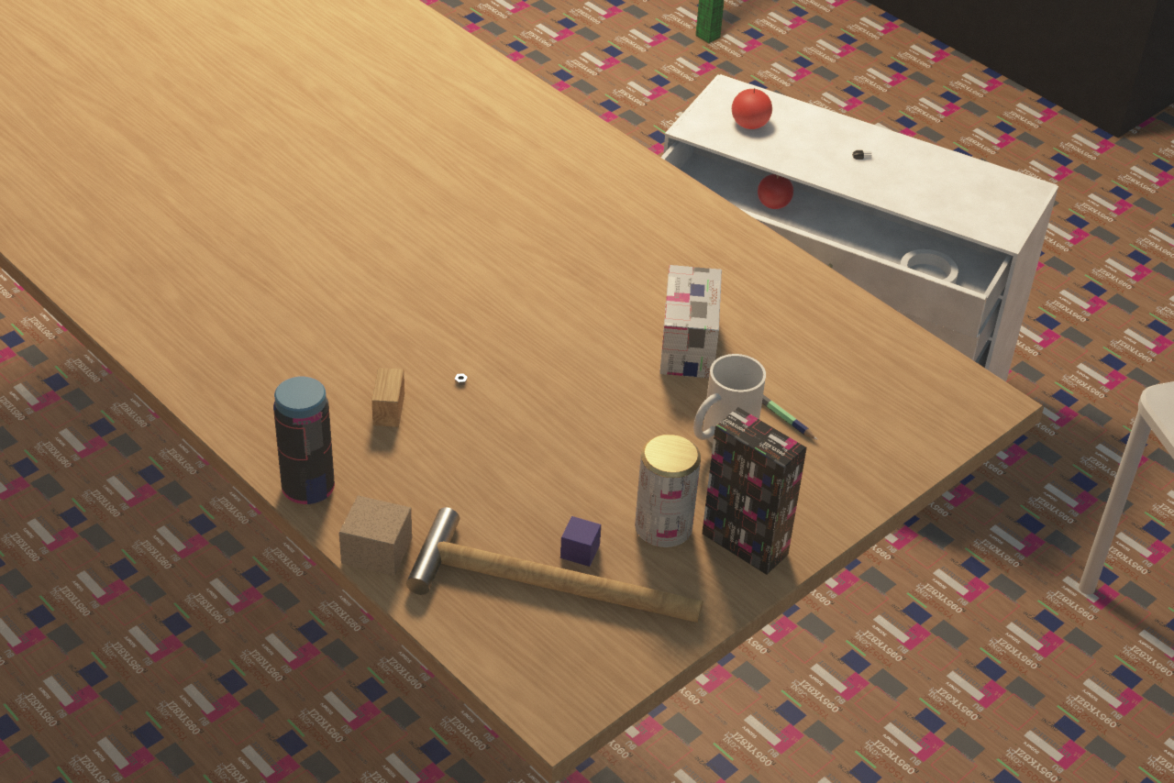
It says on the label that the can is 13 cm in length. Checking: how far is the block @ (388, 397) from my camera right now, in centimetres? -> 217
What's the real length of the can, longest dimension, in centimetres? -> 13
